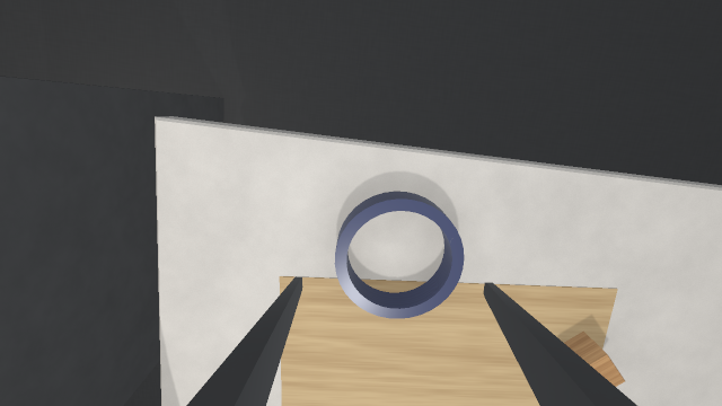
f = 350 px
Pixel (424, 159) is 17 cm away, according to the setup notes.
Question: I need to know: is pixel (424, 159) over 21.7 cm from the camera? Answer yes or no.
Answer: No.

